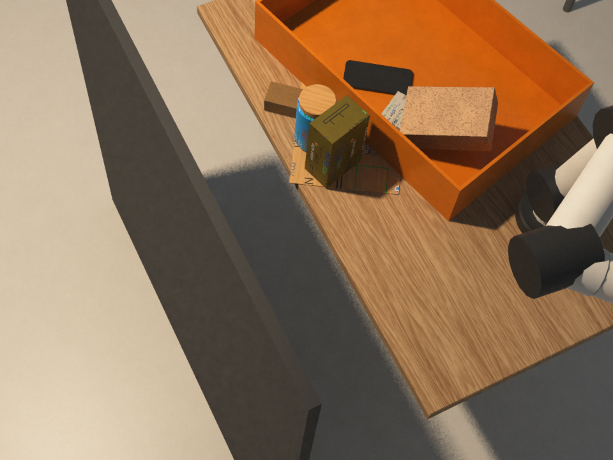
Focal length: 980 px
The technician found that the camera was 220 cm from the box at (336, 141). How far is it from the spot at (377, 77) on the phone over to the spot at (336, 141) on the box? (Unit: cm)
39 cm
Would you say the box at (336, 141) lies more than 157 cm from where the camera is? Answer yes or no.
yes
